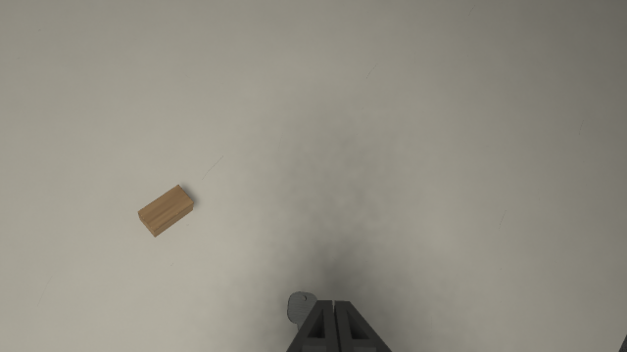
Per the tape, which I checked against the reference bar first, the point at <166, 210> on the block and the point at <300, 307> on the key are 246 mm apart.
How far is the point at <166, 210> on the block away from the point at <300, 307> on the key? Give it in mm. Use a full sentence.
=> Taking depth into account, the point at <166, 210> on the block and the point at <300, 307> on the key are 246 mm apart.
